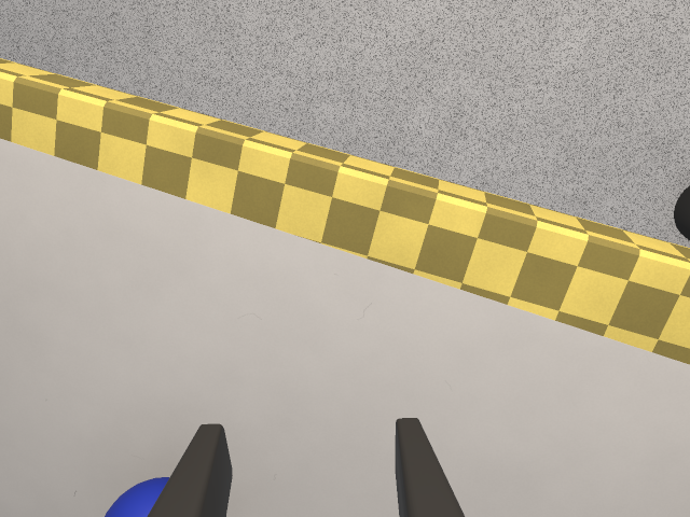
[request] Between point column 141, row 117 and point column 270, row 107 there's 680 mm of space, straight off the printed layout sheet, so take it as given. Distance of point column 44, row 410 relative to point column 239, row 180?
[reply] approx. 166 mm
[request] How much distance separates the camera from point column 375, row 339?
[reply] approx. 265 mm
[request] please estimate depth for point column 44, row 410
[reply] approx. 309 mm
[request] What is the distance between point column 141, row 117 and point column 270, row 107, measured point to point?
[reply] 680 mm
